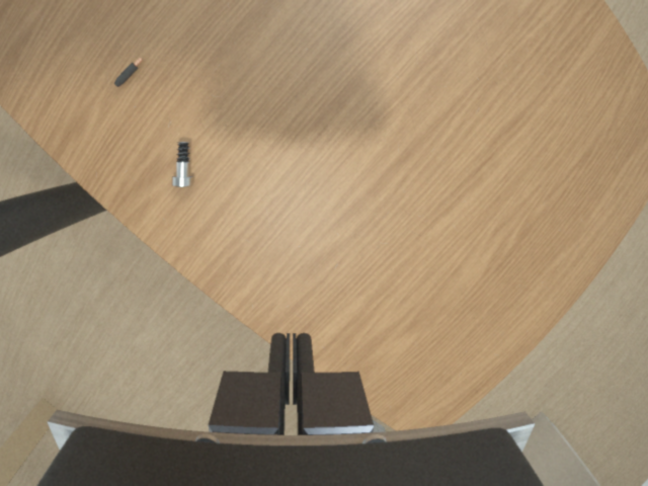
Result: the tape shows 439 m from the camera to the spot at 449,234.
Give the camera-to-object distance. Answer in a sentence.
It looks closer to 439mm, so I'd double-check that 439 m.
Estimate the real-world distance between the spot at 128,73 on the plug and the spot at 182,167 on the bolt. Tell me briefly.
133mm or so.
